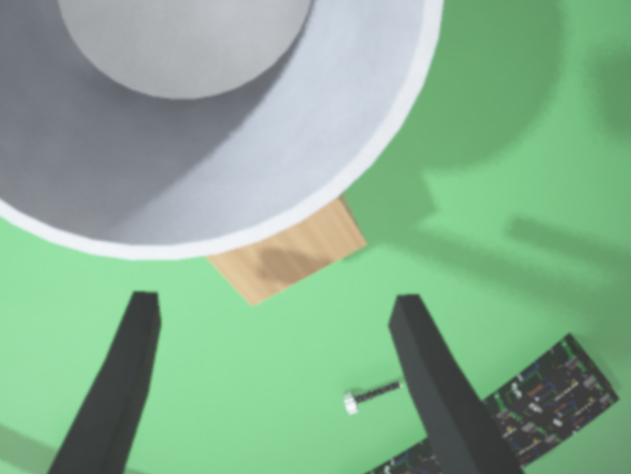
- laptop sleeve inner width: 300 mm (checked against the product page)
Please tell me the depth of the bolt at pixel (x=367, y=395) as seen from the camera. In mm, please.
about 257 mm
